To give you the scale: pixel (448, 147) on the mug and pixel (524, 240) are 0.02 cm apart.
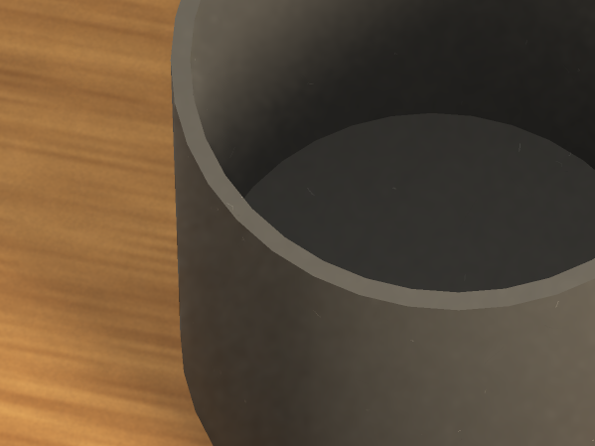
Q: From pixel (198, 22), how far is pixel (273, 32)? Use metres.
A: Around 0.04 metres
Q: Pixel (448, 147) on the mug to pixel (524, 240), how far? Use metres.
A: About 0.02 metres, going by the photo. Is 0.02 cm a typo?
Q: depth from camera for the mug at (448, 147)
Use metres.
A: Around 0.87 metres
